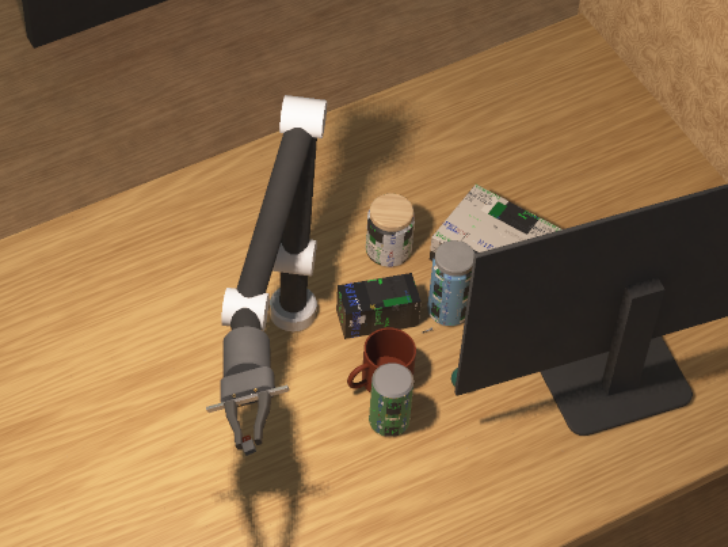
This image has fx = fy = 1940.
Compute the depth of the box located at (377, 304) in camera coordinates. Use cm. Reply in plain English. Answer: The camera is separated from the box located at (377, 304) by 320 cm.
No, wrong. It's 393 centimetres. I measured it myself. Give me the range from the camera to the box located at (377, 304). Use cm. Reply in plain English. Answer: Seen from the camera, the box located at (377, 304) lies at a depth of 393 cm.
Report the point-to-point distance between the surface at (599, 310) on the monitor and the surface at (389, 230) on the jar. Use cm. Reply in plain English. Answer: The vector from the surface at (599, 310) on the monitor to the surface at (389, 230) on the jar has a length of 52 cm.
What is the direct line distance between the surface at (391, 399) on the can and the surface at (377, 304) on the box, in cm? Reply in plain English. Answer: The surface at (391, 399) on the can and the surface at (377, 304) on the box are 27 cm apart.
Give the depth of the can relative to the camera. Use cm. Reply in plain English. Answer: Seen from the camera, the can lies at a depth of 373 cm.
